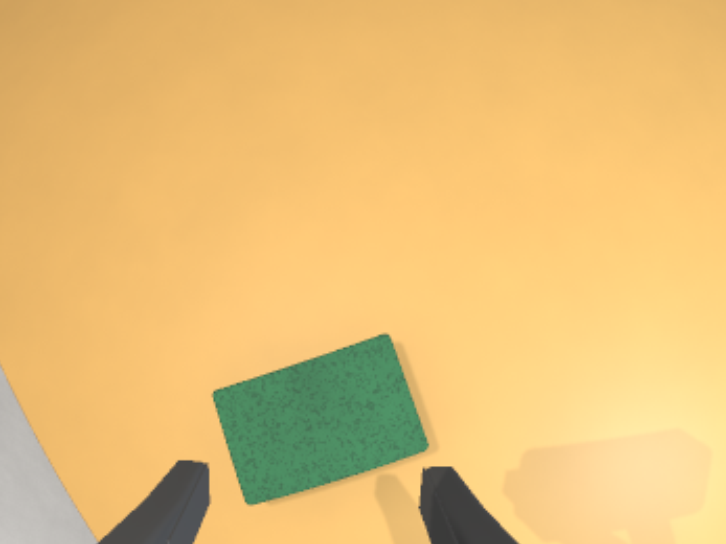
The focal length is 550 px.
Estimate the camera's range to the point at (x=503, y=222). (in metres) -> 0.365 m.
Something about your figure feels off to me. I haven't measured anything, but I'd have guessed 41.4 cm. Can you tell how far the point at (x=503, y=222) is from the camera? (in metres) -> 0.365 m.
